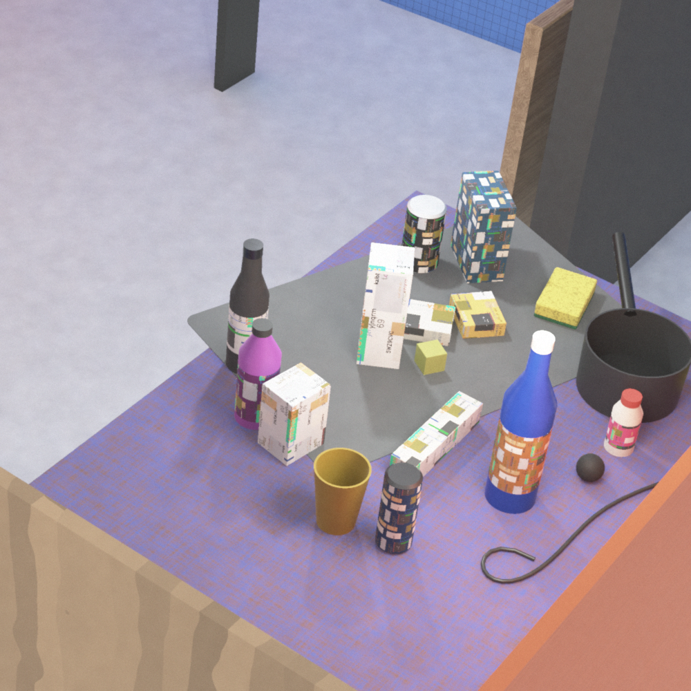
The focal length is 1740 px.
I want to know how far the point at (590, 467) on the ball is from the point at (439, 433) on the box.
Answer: 0.23 meters
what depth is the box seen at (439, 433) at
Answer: 2.58 meters
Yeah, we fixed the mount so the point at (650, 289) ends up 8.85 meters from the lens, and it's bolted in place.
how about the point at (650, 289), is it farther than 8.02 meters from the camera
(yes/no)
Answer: yes
